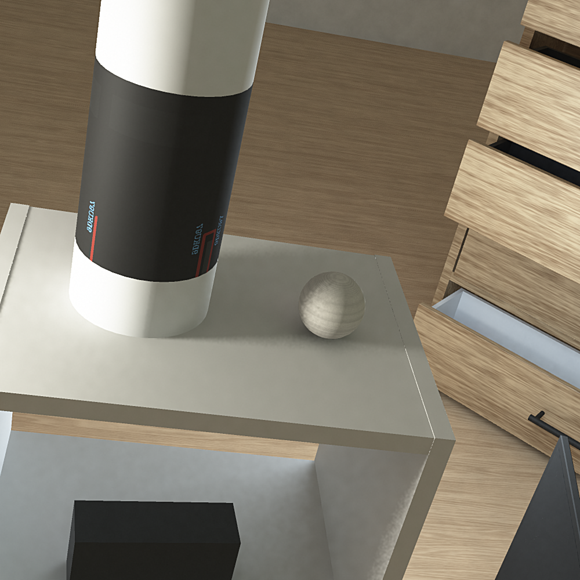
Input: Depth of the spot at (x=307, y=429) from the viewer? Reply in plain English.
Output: The spot at (x=307, y=429) sits about 547 millimeters away.
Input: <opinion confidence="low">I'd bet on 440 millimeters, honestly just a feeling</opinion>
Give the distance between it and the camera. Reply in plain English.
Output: 547 millimeters.
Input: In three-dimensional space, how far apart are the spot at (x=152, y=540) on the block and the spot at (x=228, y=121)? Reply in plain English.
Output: That's roughly 290 millimeters.
